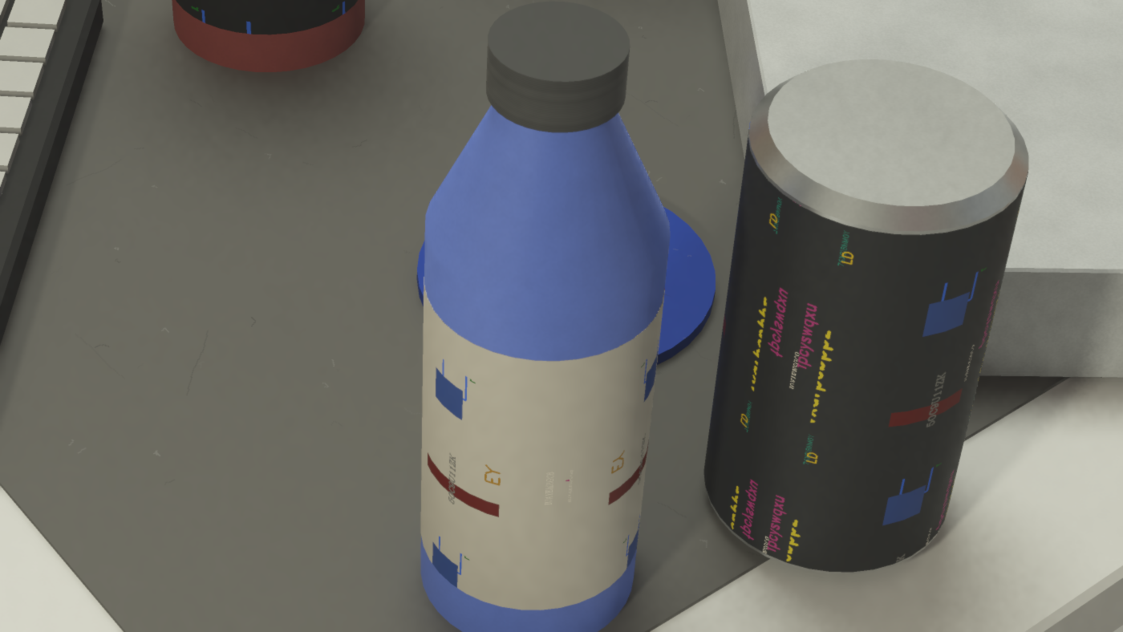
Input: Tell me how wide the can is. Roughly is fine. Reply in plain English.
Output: About 6 cm across.
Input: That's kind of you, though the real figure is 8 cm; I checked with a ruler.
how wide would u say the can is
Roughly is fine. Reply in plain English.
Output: 8 cm
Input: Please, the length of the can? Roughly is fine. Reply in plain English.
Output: It's 17 cm long.
